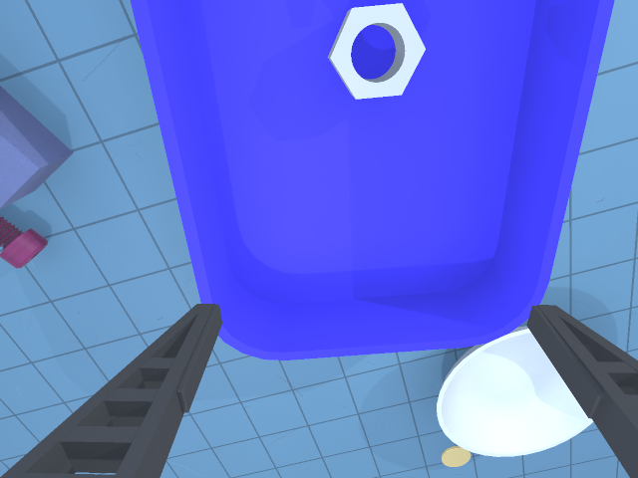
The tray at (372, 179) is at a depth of 7.5 inches.
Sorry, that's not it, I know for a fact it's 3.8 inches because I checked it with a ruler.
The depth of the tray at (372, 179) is 3.8 inches.
